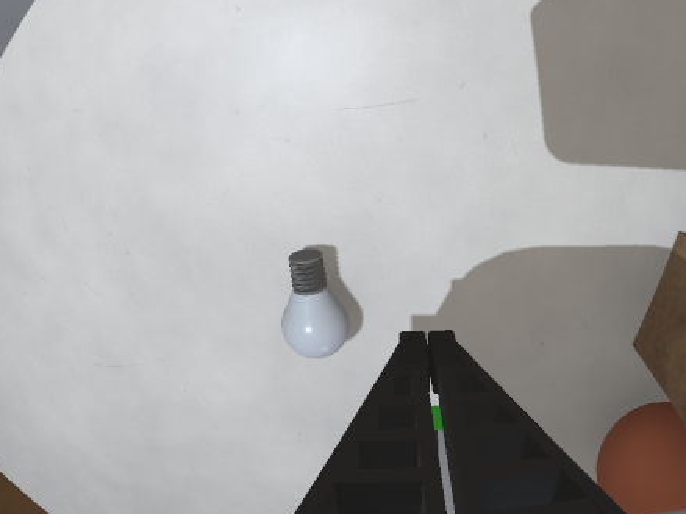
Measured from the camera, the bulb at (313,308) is 160 mm away.
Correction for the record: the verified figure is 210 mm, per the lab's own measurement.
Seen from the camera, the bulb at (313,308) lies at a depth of 210 mm.
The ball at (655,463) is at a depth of 189 mm.
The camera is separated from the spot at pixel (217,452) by 292 mm.
